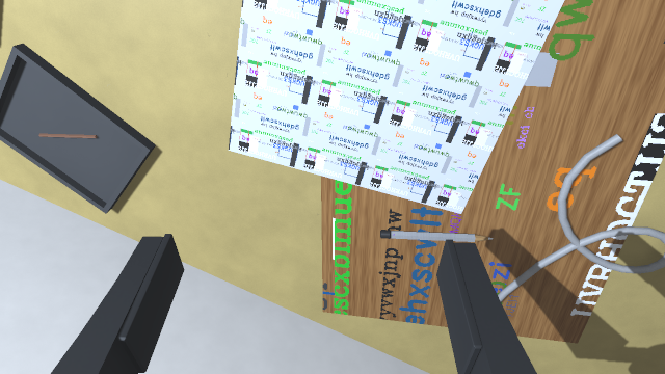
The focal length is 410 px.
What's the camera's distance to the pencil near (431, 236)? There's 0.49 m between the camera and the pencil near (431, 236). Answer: 0.49 m.
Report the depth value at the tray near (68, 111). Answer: 0.488 m.
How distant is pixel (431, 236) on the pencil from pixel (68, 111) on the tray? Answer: 0.457 m.
